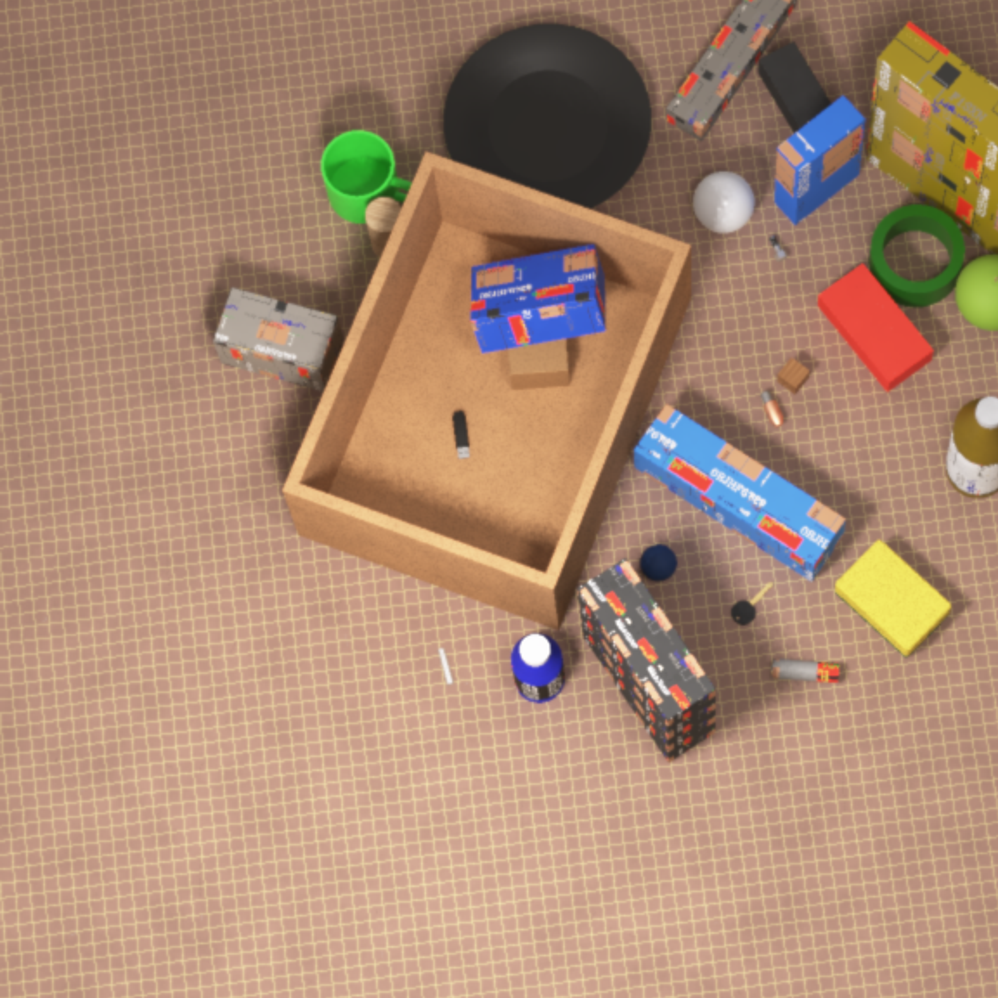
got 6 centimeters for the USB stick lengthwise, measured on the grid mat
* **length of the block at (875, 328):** 13 centimeters
